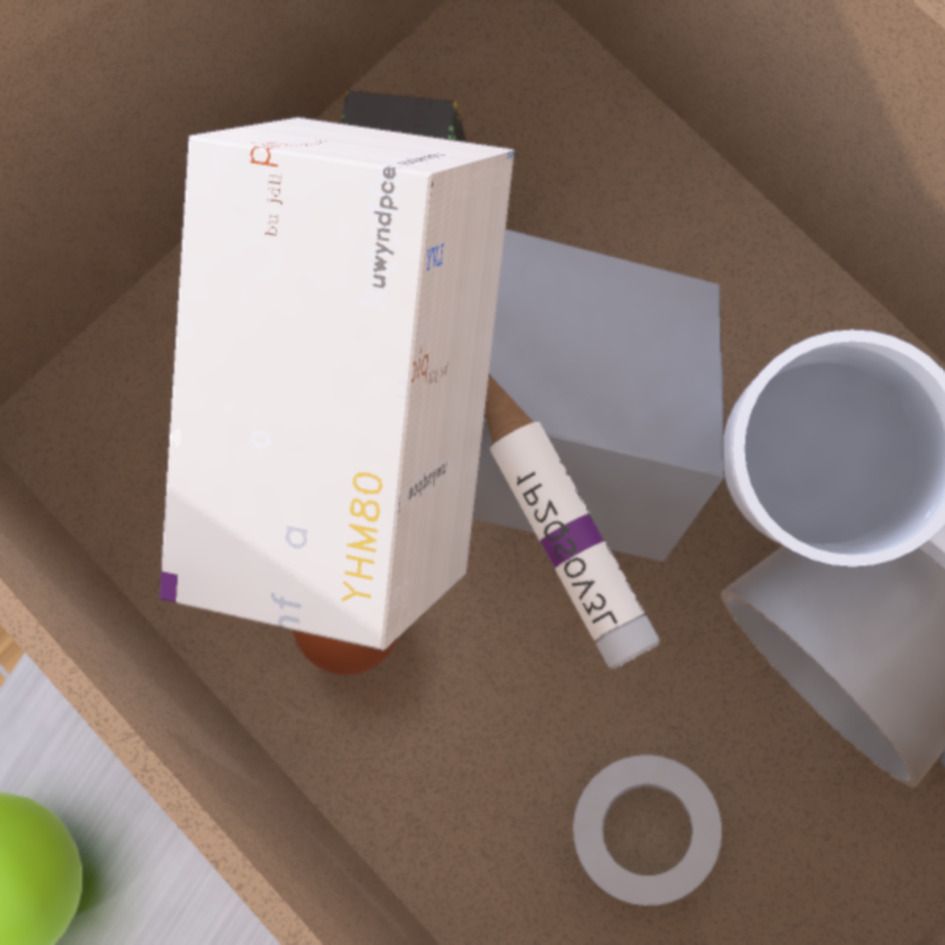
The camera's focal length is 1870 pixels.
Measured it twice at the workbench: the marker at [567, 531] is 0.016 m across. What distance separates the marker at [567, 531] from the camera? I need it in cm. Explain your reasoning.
Actual span = 1.6 cm, as given
Opposite edges: (535, 530), (582, 504)
Span in the image = sqrt((582 - 535)^2 + (530 - 504)^2) = 54 px
Depth = focal length * actual span / span in the image = 1870 * 1.6 / 54 = 55.4 cm
